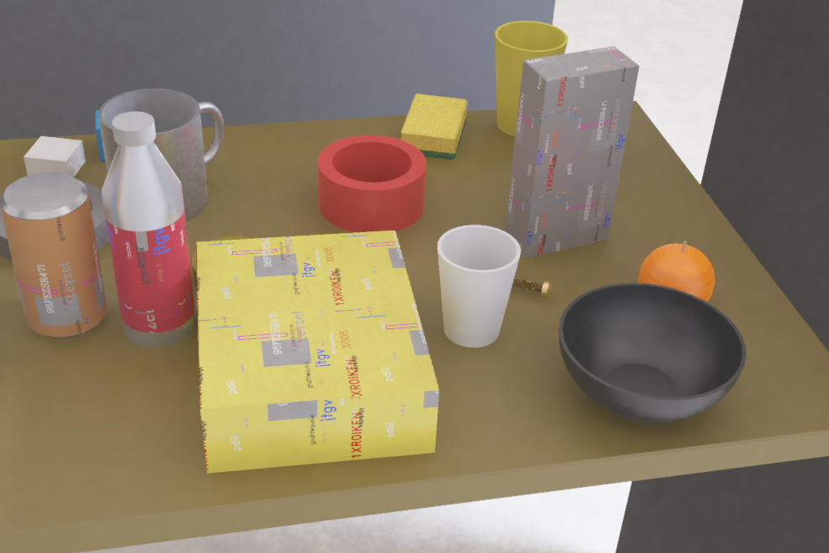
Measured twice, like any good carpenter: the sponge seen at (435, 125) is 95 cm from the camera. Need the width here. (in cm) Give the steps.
Distance from the camera ≈ 95.0 cm (from the question)
Edges: (404, 122), (463, 130)
Span in the image = √((463 - 404)² + (130 - 122)²) = 60 px
Focal length ≈ 1120 px
Physical span = distance from the camera · span in the image / focal length = 95.0 · 60 / 1120 = 5.1 cm
